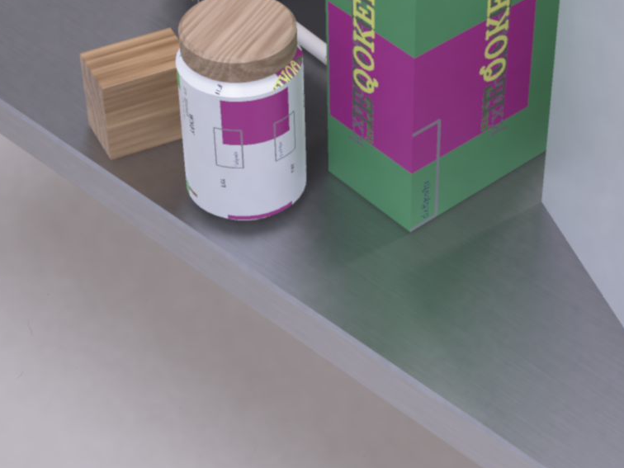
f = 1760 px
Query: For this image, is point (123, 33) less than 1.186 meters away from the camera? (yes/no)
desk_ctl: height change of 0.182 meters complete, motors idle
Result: yes
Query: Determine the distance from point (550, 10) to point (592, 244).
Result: Close to 0.116 meters.
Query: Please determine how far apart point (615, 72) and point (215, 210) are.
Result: About 0.218 meters apart.
